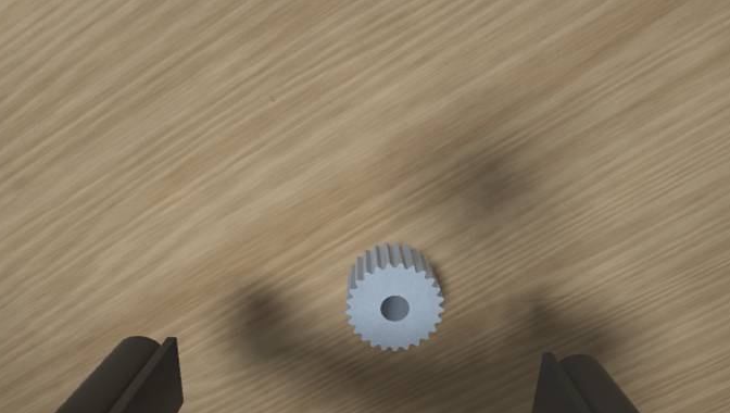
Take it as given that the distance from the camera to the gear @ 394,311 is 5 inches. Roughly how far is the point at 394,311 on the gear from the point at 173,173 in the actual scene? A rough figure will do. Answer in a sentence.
Measured in 3D, the distance from the point at 394,311 on the gear to the point at 173,173 is 3 inches.

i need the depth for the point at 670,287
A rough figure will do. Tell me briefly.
The scene depth at the point at 670,287 is 5 inches.

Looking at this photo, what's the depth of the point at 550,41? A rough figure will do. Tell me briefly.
The scene depth at the point at 550,41 is 5 inches.

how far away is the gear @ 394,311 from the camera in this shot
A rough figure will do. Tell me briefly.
The scene depth at the gear @ 394,311 is 5 inches.

